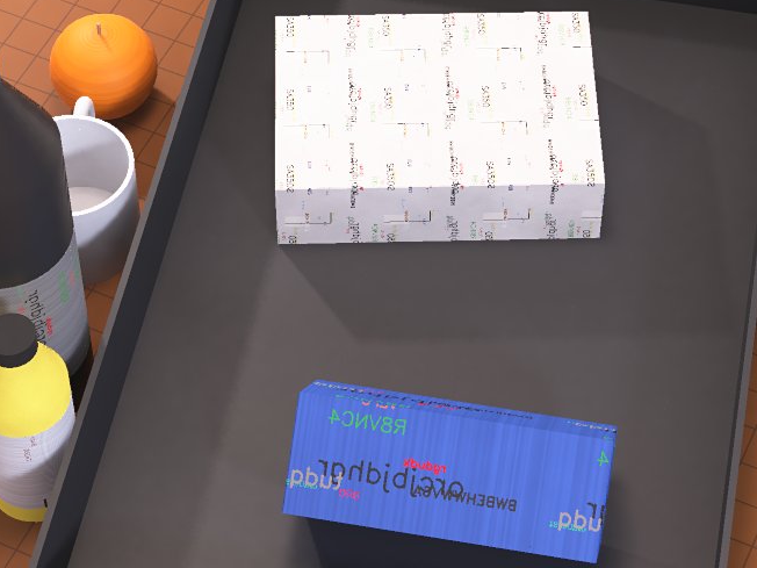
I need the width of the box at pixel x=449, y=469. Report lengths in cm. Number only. 8
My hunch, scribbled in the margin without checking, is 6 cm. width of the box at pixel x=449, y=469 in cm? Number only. 8
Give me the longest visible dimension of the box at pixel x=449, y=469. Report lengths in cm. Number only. 19
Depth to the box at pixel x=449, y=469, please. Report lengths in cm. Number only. 154
